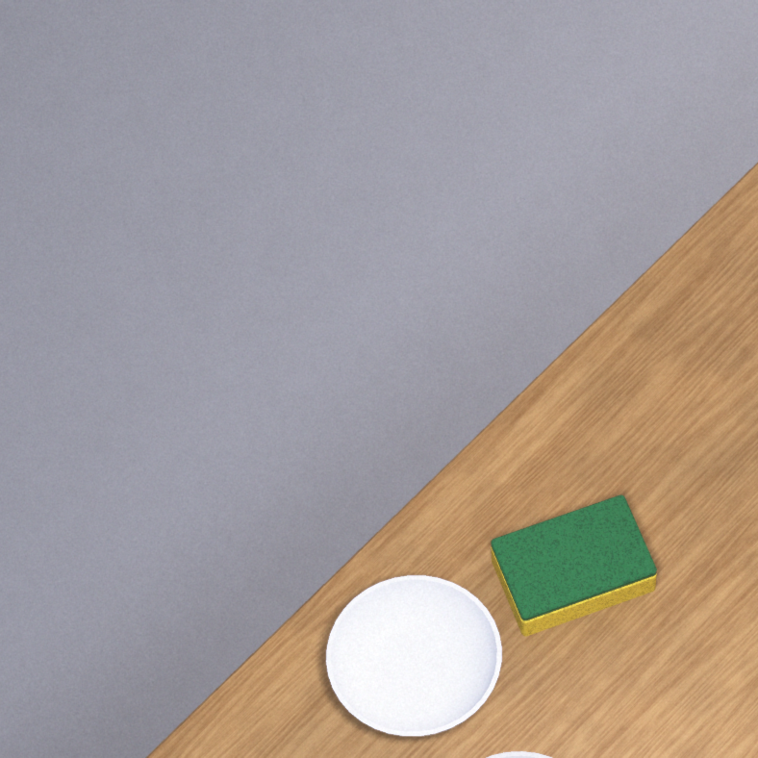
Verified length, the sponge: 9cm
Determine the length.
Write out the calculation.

Actual size = 9.0 cm, as given
Answer: 9.0 cm
